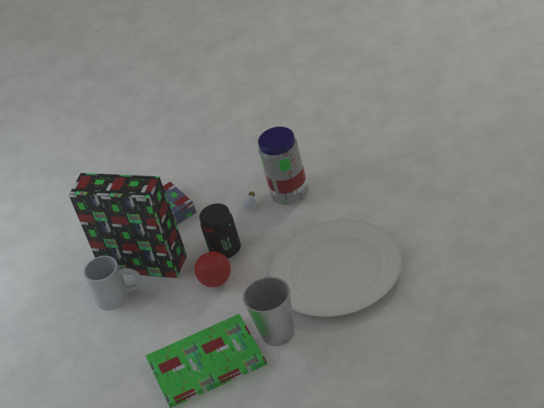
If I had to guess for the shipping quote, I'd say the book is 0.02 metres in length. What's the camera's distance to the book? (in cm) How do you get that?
Physical size ≈ 18.2 cm
Edge pixels: (157, 382), (253, 338)
Apparent size = √((253 - 157)² + (382 - 338)²) = 106 px
Focal length ≈ 1260 px
Distance = focal length · physical size / apparent size = 1260 · 18.2 / 106 = 216.3 cm
